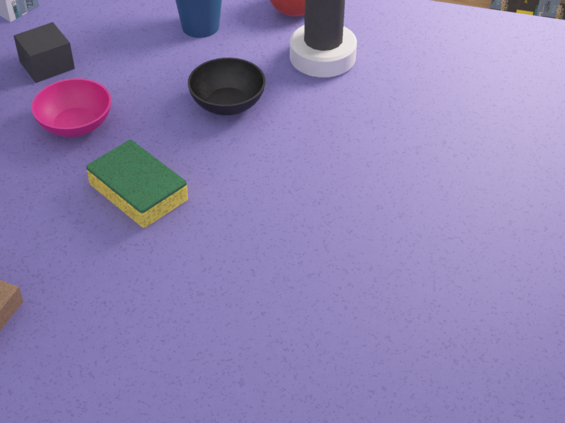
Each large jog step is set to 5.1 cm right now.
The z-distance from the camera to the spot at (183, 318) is 107.5 cm.
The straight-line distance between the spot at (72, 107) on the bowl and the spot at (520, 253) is 62.1 cm.
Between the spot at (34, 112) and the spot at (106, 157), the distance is 13.5 cm.
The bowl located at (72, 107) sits 132 cm from the camera.
